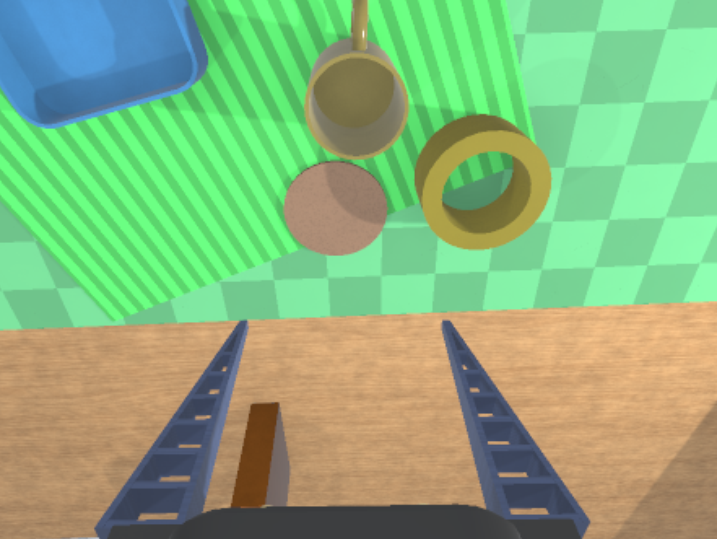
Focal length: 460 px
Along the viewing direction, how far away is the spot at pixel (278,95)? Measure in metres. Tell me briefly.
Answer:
I'd say 0.387 meters.
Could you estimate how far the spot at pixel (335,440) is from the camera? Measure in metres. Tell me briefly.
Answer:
Estimated at 1.628 meters.
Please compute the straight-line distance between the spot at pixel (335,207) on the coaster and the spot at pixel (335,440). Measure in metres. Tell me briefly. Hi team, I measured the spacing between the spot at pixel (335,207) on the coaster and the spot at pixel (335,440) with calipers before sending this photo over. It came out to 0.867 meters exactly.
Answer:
It comes to 0.867 meters.
